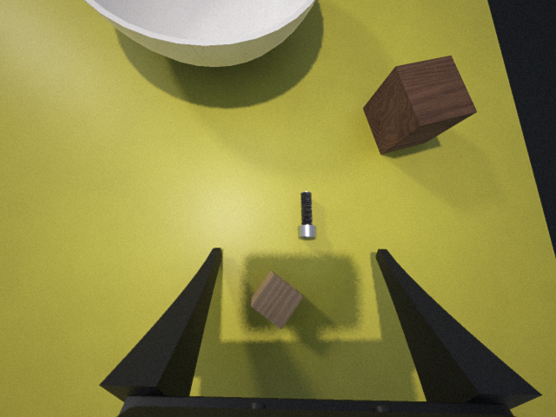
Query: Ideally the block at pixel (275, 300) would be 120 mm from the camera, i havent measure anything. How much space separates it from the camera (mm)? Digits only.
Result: 118
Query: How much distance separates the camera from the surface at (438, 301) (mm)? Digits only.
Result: 148
